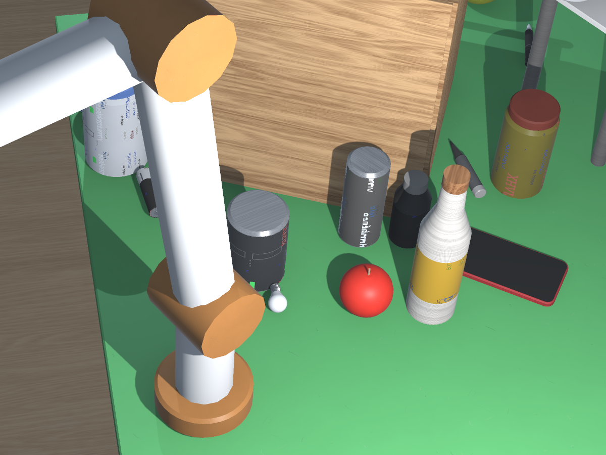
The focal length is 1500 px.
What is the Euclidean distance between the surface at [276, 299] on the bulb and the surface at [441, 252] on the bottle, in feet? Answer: My estimate is 0.7 feet.
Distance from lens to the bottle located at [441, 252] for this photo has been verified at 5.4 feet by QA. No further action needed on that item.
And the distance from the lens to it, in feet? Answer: The camera is 5.4 feet from the bottle located at [441, 252].
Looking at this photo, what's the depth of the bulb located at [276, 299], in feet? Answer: 5.7 feet from the camera.
